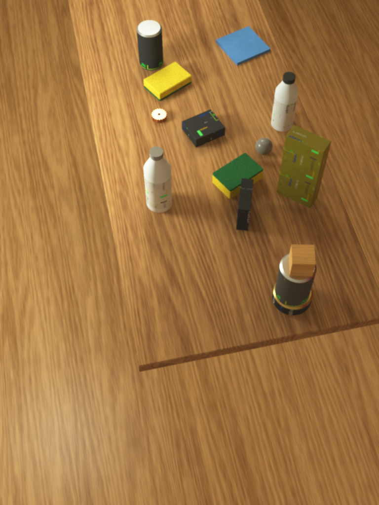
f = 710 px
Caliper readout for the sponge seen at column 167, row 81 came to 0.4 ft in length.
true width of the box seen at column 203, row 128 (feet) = 0.3
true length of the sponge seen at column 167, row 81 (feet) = 0.4
